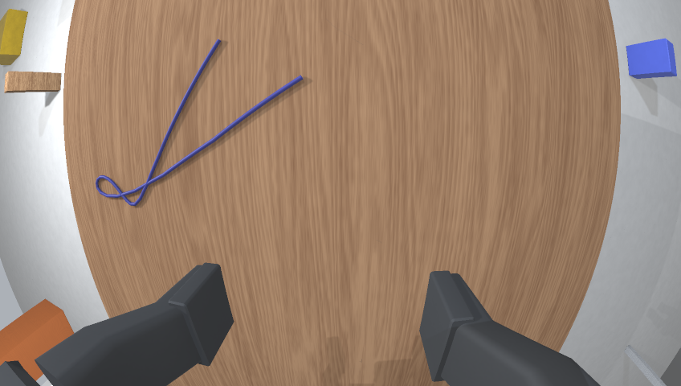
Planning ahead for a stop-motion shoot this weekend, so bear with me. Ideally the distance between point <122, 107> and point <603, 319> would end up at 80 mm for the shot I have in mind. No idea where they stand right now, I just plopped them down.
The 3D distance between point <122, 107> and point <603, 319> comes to 2098 mm.
